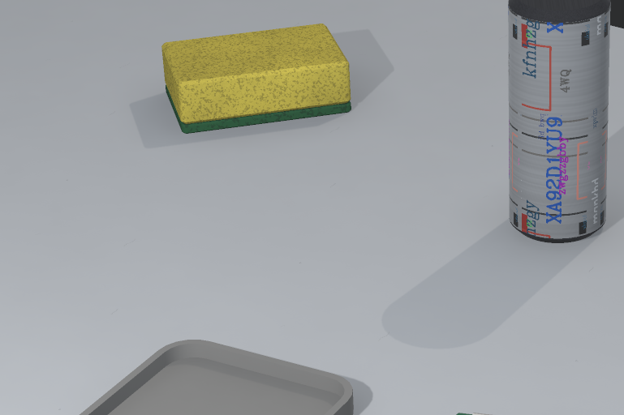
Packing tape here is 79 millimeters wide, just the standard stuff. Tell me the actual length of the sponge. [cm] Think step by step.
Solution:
Depth ≈ 124.3 cm
Opposite edges: (165, 89), (348, 67)
Span in the image = √((348 − 165)² + (89 − 67)²) = 184 px
Focal length ≈ 2040 px
Real span = depth × span in the image / focal length = 124.3 × 184 / 2040 = 11.2 cm
